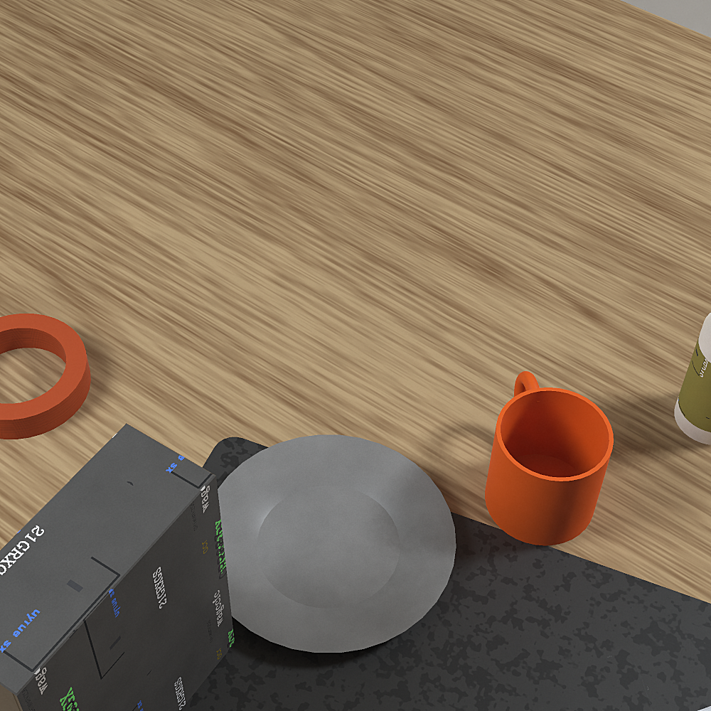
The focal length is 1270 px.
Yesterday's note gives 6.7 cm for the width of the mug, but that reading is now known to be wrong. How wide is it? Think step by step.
Depth ~ 86.7 cm
Opposite edges: (493, 447), (602, 479)
Span in pixels = sqrt((602 - 493)**2 + (479 - 447)**2) = 114 px
Real span = depth * span in pixels / focal length = 86.7 * 114 / 1270 = 7.8 cm
